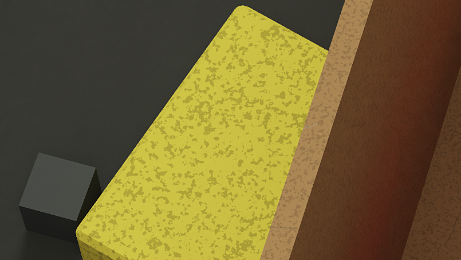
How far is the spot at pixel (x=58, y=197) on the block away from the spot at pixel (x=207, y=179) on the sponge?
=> 1.9 inches
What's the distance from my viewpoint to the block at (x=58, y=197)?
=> 35.6 inches
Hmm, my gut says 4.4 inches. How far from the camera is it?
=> 35.6 inches
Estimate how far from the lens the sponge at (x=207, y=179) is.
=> 35.3 inches
